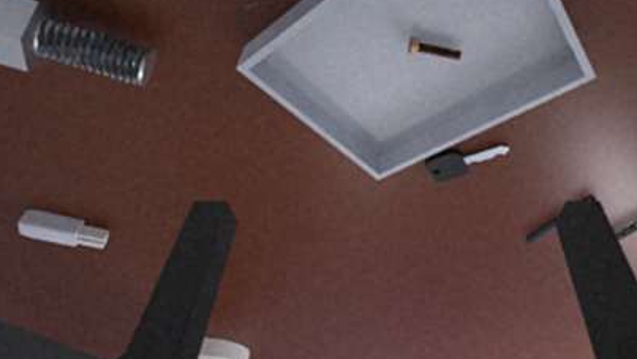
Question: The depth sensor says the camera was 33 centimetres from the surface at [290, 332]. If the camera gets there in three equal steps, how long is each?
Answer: 11 centimetres

